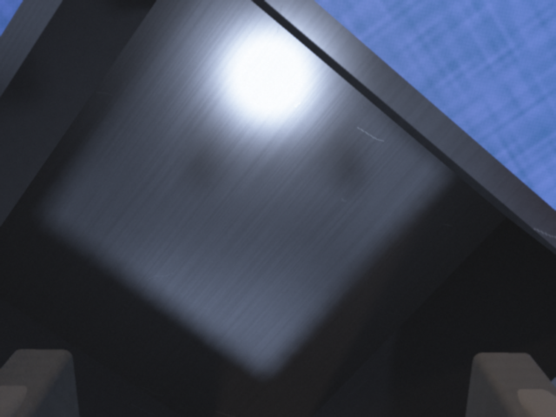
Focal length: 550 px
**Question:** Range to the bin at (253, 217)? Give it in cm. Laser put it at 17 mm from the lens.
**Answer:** About 17.3 cm, going by the photo. Is 17 mm a typo?

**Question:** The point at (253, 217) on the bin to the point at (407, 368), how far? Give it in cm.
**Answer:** 6.6 cm.

